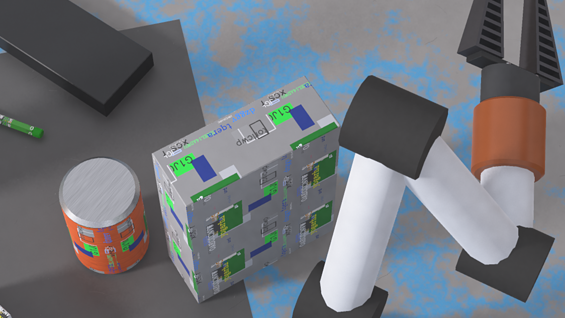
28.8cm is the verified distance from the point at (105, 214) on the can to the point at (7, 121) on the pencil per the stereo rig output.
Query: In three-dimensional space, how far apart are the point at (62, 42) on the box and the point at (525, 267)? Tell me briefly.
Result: I get 74.6cm.
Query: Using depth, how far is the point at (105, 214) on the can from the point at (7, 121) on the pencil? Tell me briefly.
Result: It's 28.8cm, as stated.
